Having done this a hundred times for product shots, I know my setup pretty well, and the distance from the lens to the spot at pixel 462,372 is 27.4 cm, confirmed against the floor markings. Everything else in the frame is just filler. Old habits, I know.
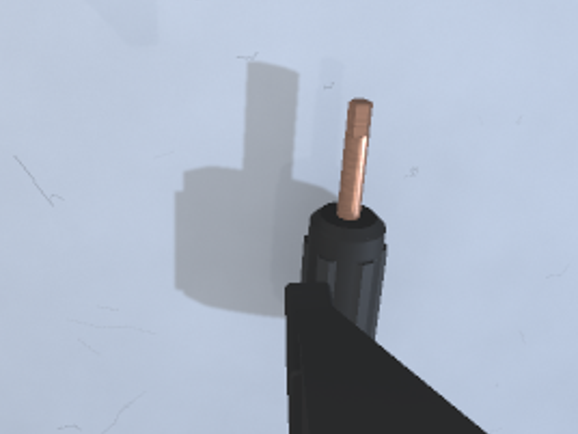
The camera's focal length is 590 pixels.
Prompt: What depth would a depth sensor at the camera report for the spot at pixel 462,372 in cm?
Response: 27.4 cm

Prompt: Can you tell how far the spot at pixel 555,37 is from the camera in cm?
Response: around 20.4 cm

